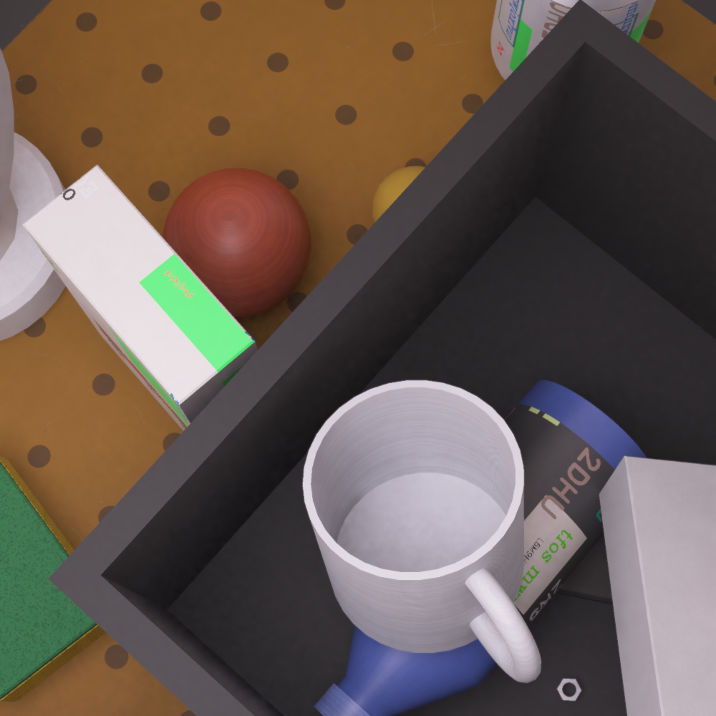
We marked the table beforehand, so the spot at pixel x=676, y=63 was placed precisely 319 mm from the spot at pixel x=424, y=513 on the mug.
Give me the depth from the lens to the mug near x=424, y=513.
approx. 637 mm
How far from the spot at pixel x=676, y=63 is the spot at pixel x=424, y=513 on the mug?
319 mm
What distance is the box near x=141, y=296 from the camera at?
approx. 567 mm
